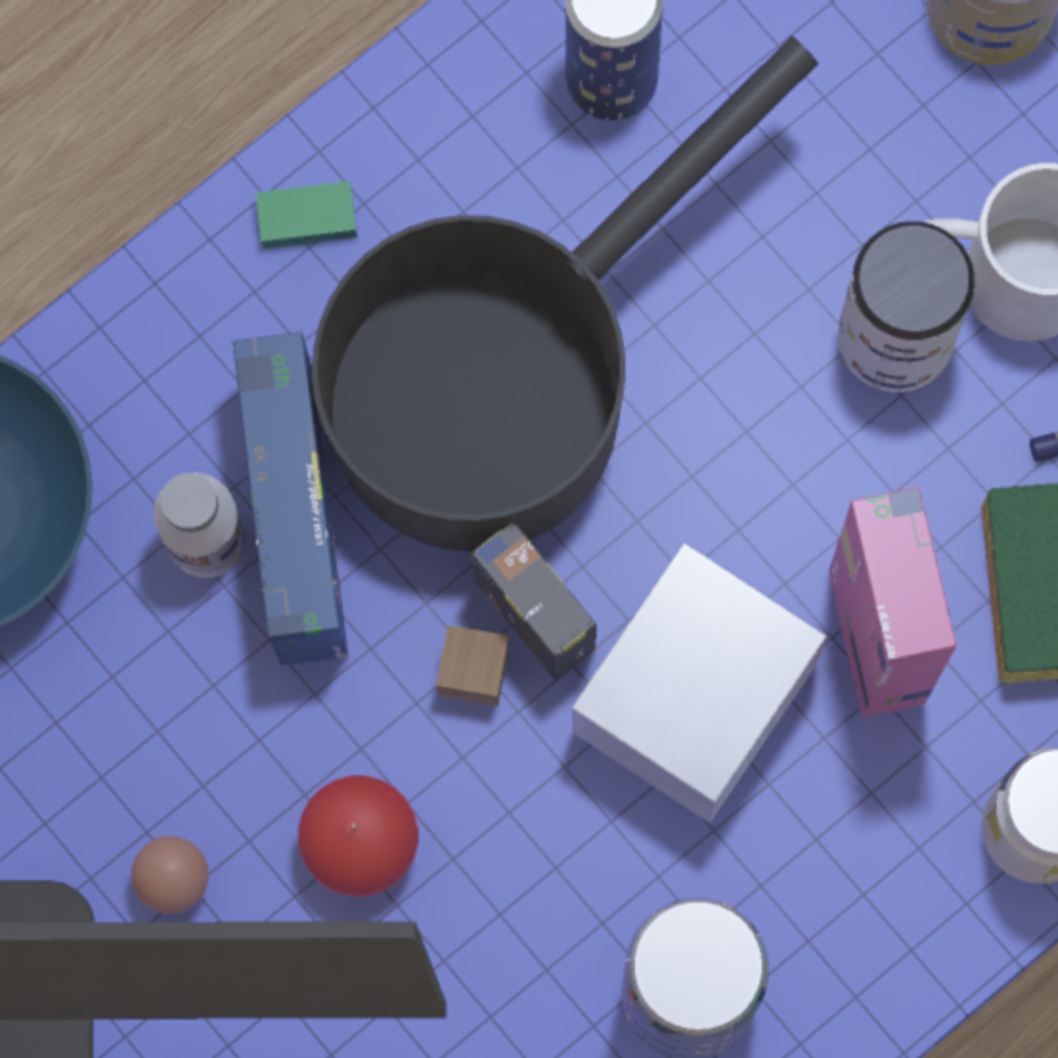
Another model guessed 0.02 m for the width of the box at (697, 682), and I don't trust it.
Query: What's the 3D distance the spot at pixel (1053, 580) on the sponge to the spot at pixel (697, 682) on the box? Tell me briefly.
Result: Approximately 0.21 m.
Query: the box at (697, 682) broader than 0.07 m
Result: yes
